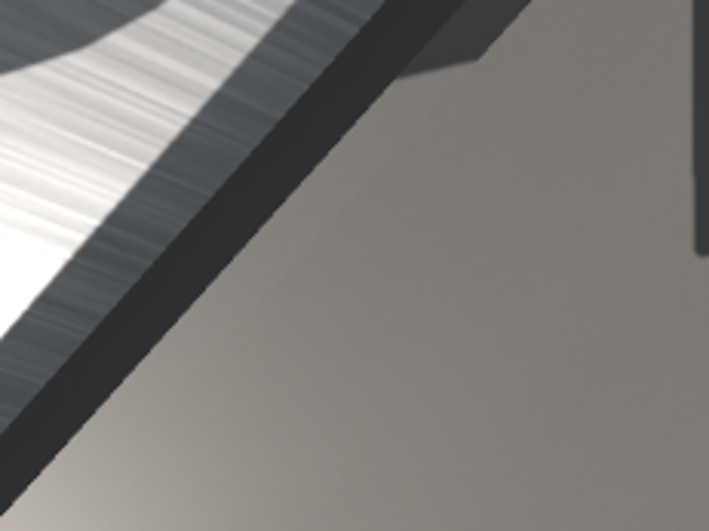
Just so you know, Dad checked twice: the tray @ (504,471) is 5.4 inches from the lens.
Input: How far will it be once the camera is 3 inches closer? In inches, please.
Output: 2.4
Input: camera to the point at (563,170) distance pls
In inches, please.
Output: 5
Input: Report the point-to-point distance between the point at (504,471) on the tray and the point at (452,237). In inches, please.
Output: 1.1
